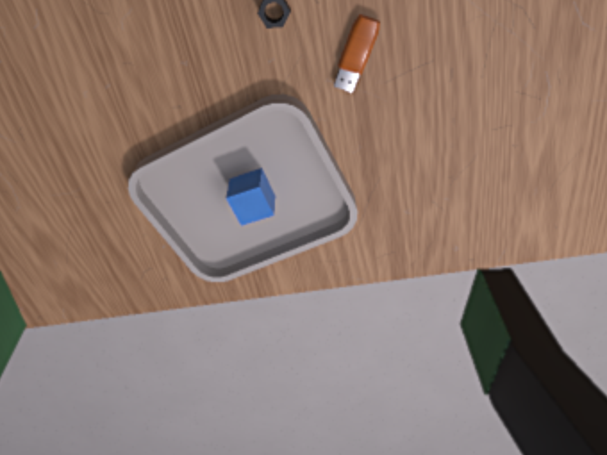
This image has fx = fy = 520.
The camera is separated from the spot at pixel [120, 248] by 39.8cm.
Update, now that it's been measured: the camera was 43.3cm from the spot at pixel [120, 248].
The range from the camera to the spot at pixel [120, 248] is 43.3cm.
